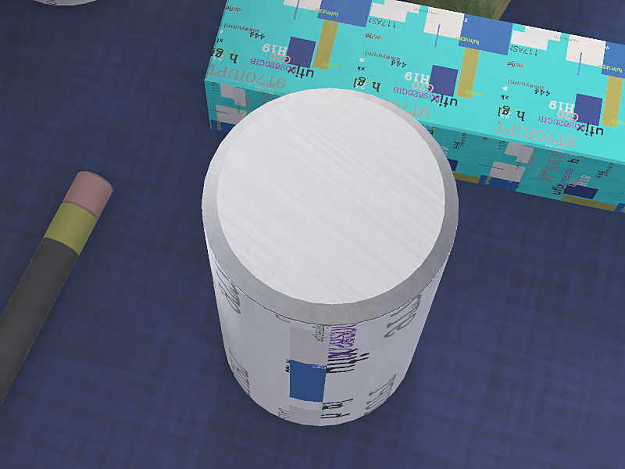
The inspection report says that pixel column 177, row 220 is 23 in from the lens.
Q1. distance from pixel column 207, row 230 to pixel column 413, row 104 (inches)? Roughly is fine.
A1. approx. 7 in

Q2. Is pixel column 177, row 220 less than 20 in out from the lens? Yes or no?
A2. no

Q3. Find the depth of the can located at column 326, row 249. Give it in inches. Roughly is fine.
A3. approx. 16 in

